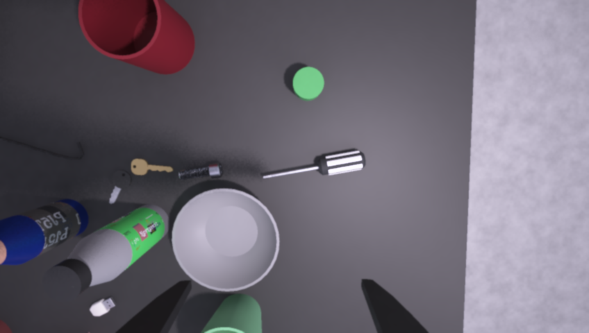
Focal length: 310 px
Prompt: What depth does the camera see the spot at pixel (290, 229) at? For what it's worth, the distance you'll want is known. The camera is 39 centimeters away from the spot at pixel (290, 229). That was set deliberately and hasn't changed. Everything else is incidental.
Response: 39 centimeters

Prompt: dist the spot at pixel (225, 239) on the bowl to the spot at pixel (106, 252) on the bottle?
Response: 14 centimeters

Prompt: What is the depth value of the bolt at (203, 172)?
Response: 36.5 centimeters

